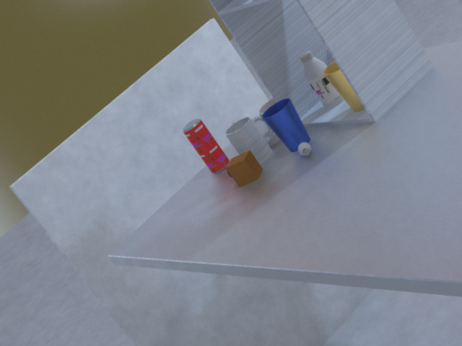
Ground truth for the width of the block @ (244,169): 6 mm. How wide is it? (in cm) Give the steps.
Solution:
6 mm can't be right, so I'll go by the picture.
Distance from the camera ≈ 218.1 cm
Opposite edges: (232, 177), (256, 160)
Span in the image = √((256 - 232)² + (177 - 160)²) = 29 px
Focal length ≈ 980 px
True span = distance from the camera × span in the image / focal length = 218.1 × 29 / 980 = 6.5 cm
